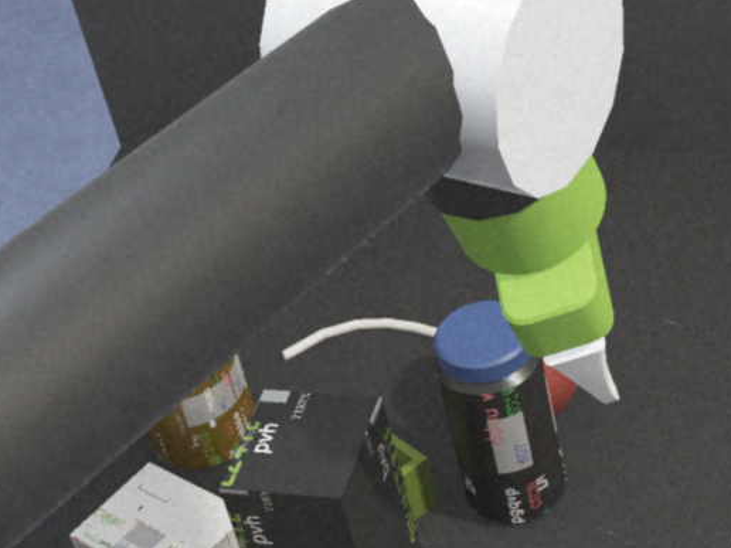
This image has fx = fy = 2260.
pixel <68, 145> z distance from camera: 2837 mm
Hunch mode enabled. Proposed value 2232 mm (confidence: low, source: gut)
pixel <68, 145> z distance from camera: 2837 mm
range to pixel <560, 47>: 911 mm
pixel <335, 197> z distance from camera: 828 mm
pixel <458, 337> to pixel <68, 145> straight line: 1628 mm
